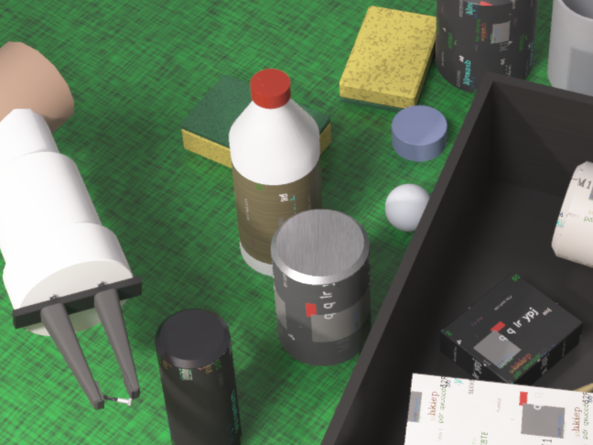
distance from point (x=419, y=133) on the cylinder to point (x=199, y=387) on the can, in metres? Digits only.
0.37
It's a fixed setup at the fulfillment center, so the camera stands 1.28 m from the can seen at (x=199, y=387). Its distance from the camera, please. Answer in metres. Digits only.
1.28
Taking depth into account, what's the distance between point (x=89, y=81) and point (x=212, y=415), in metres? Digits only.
0.44
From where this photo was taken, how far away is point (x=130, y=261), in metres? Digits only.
1.5
